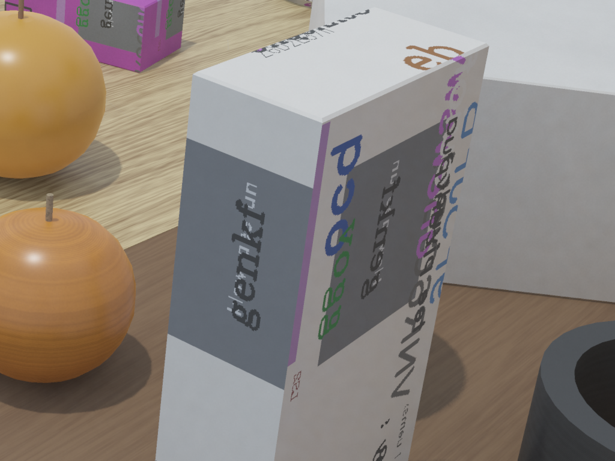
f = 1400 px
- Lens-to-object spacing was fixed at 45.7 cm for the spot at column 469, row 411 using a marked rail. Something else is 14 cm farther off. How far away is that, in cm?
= 59.7
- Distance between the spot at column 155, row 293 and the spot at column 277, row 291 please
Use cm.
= 20.1
